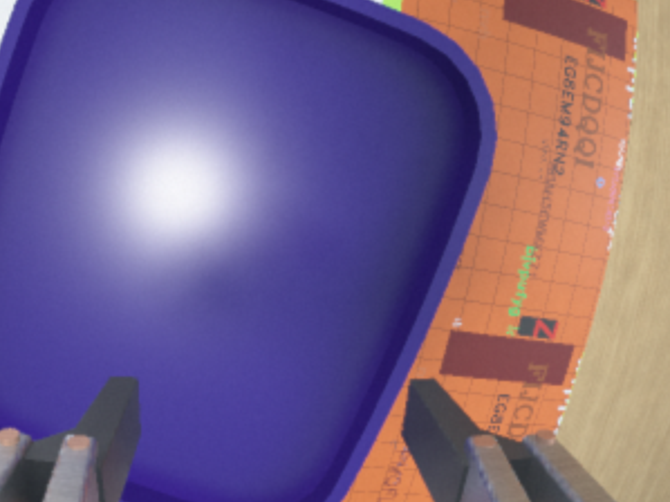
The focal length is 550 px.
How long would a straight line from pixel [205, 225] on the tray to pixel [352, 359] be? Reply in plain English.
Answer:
Roughly 0.097 m in a straight line.
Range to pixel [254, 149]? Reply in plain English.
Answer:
Roughly 0.244 m.
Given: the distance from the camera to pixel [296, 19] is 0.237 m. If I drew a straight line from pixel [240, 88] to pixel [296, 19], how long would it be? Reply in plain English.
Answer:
I get 0.042 m.
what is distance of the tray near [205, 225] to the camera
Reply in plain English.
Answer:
Depth: 0.246 m.
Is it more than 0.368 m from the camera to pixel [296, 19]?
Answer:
no
